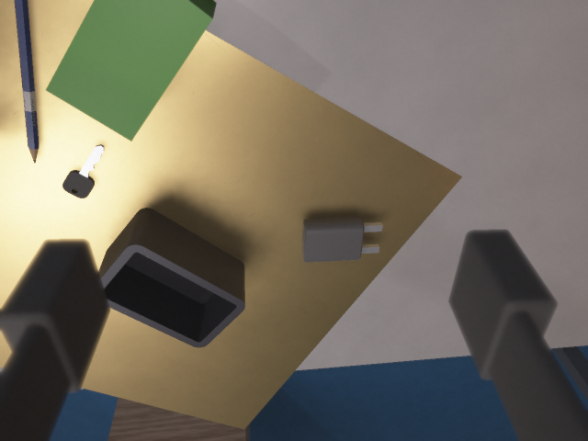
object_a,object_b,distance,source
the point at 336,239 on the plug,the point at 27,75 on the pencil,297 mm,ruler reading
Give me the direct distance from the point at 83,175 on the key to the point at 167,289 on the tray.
147 mm.

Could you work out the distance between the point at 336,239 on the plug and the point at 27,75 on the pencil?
297 mm.

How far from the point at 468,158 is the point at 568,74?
107 mm.

